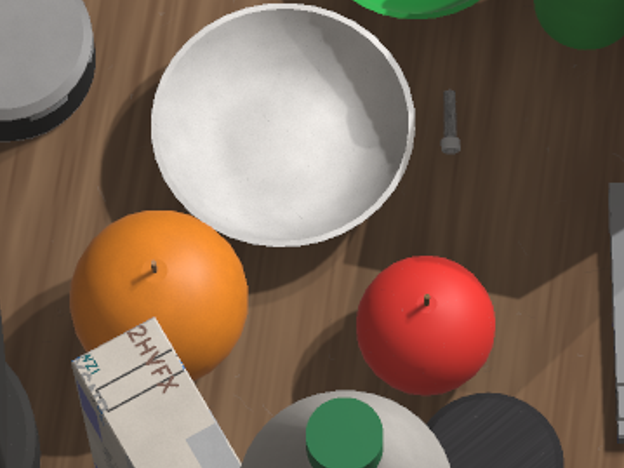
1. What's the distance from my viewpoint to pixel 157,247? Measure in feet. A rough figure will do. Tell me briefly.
Estimated at 6 feet.
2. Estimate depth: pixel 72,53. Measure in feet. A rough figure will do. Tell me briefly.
Its depth is about 6 feet.
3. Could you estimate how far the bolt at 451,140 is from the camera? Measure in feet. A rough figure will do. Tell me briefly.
Approximately 6 feet.
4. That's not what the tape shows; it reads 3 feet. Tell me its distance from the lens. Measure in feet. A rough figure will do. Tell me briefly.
3 feet, going by the figure you gave.
